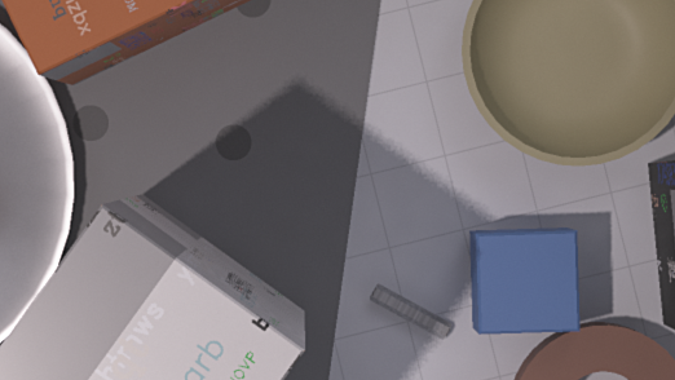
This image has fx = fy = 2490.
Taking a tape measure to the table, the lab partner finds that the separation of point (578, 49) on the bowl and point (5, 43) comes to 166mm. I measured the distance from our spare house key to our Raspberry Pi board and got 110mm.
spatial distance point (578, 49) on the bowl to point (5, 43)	166mm
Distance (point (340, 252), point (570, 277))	71mm
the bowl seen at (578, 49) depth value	727mm
